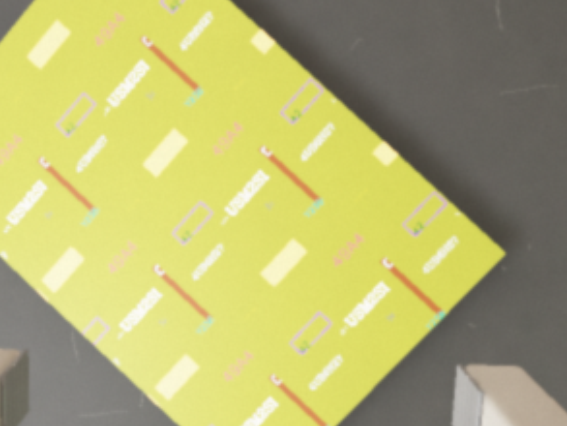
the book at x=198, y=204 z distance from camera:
0.351 meters
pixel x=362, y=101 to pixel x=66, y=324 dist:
0.18 meters
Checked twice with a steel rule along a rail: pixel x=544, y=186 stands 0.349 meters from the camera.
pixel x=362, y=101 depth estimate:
0.354 meters
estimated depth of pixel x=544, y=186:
0.349 meters
